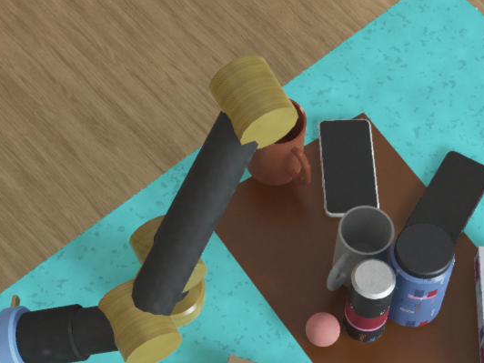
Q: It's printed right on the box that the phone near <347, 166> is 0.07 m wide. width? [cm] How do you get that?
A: Physical size: about 7.0 cm (as stated)
Answer: 7.0 cm
